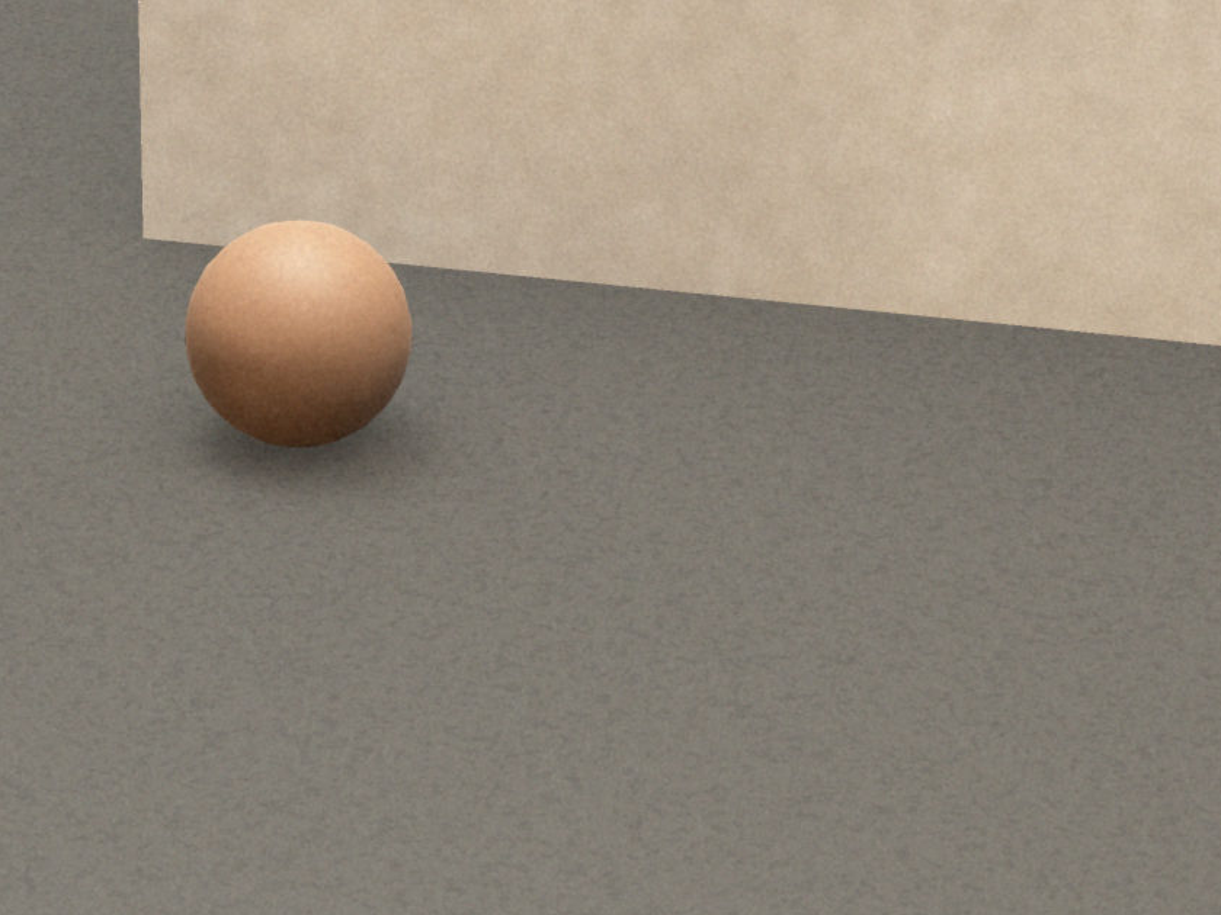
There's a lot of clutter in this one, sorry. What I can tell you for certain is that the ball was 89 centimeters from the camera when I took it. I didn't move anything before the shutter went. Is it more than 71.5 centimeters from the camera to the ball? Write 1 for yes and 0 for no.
1
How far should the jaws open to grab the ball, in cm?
4.8 centimeters wide.
